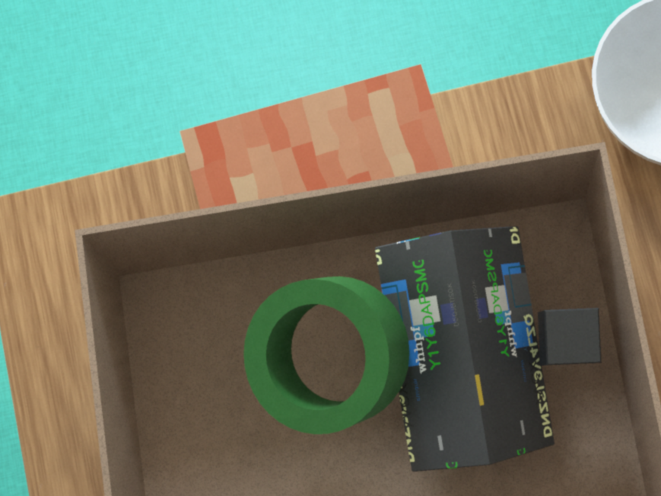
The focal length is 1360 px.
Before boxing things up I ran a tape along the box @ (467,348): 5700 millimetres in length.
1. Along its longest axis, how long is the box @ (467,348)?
About 168 millimetres, going by the photo. Is 5700 millimetres a typo?
